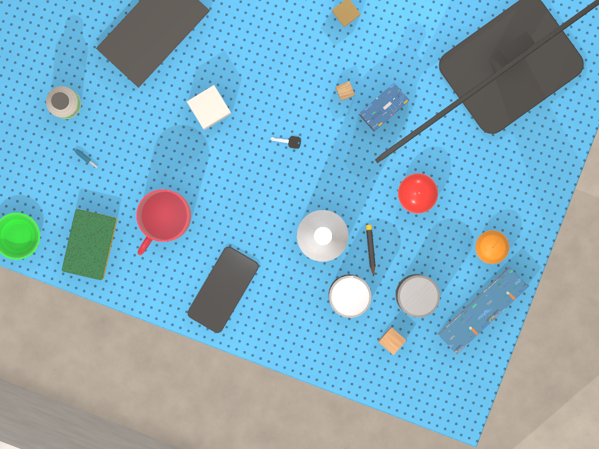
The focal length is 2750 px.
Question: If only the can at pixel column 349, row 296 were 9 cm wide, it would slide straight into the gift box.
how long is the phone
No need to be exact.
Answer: ~14 cm.

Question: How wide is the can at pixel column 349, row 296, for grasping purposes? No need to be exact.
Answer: ~7 cm.

